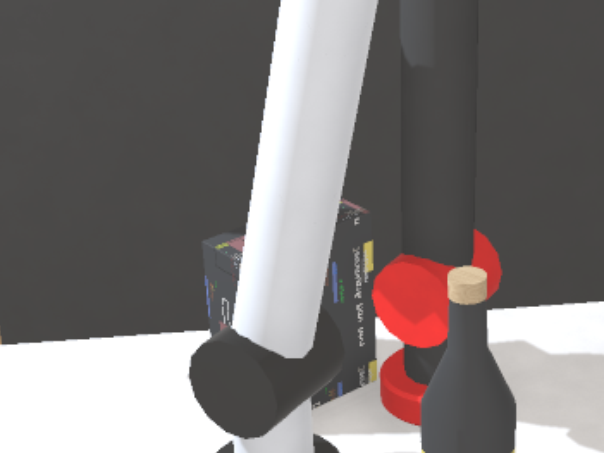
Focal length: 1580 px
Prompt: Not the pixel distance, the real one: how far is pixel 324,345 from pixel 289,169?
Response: 0.21 metres

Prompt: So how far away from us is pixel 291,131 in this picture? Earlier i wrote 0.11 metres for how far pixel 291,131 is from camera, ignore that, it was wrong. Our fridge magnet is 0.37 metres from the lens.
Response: 1.23 metres

